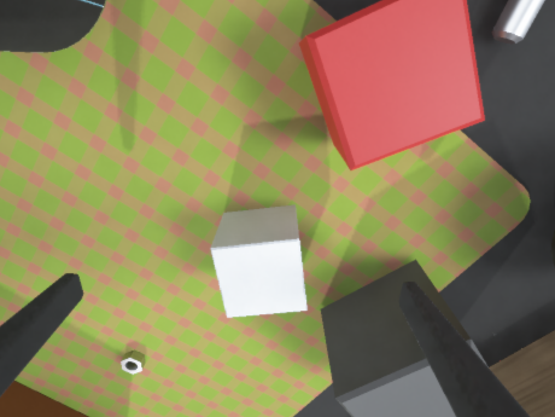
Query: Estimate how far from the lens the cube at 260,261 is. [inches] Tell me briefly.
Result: It's about 4.2 in away.
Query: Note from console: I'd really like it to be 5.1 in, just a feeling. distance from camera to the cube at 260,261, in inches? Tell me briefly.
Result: It's about 4.2 in away.
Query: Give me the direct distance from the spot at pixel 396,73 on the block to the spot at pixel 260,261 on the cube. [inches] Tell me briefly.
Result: 2.6 in or so.
